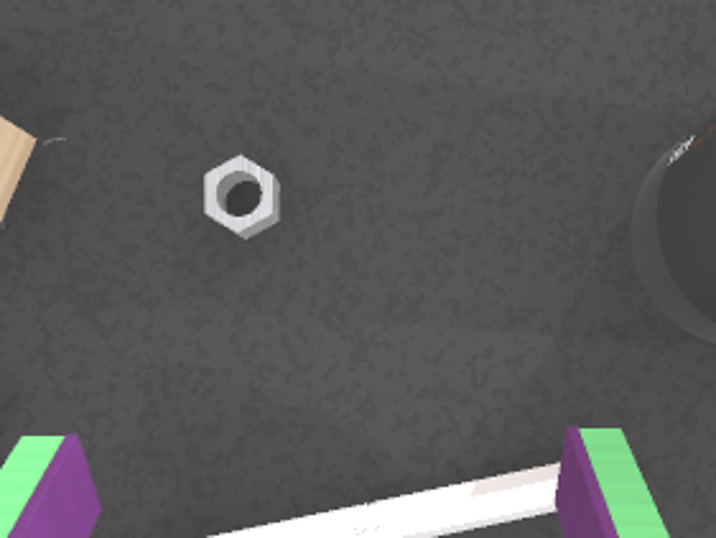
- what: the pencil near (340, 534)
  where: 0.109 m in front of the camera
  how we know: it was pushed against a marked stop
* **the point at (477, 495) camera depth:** 0.108 m.
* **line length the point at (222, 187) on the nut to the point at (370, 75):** 0.032 m.
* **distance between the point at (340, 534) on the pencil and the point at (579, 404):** 0.046 m.
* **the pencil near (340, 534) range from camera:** 0.109 m.
